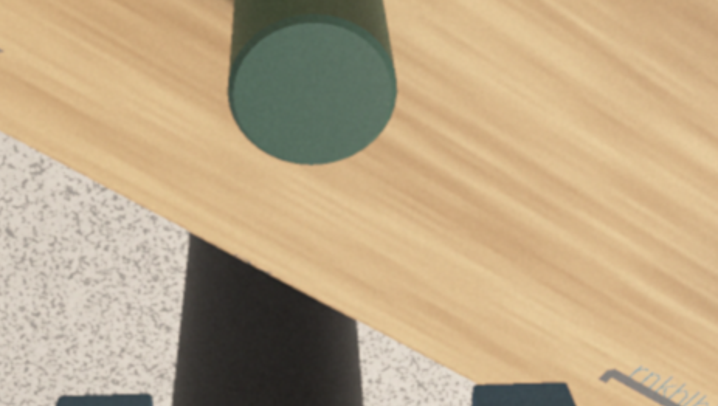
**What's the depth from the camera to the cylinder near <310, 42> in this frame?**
19.8 centimetres

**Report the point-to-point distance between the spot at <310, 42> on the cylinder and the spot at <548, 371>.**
13.3 centimetres

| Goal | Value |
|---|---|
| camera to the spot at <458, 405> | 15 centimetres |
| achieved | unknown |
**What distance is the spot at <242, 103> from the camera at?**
20.3 centimetres

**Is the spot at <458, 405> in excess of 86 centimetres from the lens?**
Yes

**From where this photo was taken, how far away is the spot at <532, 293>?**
28.8 centimetres

